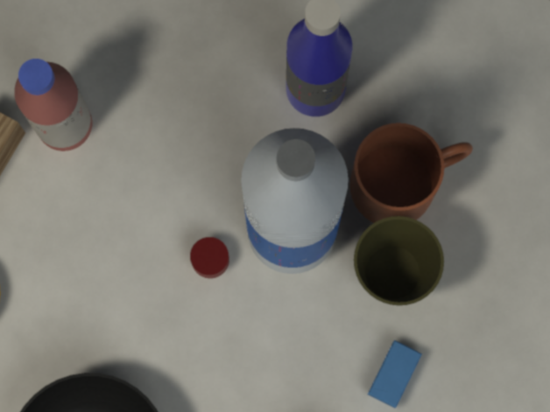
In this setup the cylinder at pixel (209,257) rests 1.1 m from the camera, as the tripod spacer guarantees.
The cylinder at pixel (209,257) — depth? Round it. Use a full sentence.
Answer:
The cylinder at pixel (209,257) is at a depth of 1.1 m.
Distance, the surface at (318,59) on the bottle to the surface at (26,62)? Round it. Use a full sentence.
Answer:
The 3D distance between the surface at (318,59) on the bottle and the surface at (26,62) comes to 0.2 m.
